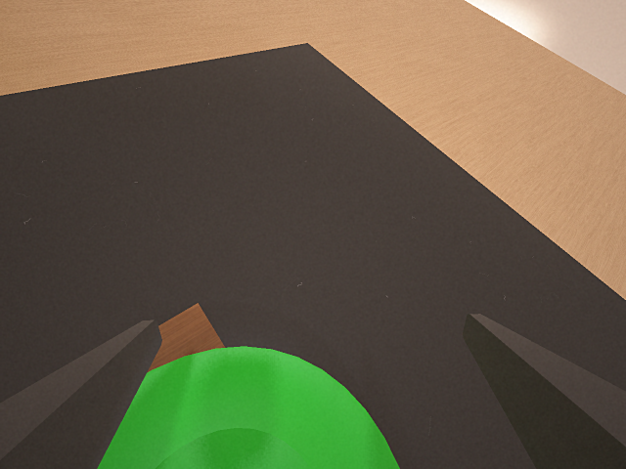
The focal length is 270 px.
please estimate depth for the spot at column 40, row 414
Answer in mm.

approximately 56mm

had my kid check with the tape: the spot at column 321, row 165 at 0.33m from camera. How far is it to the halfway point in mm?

165mm

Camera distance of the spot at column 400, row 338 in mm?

approximately 238mm

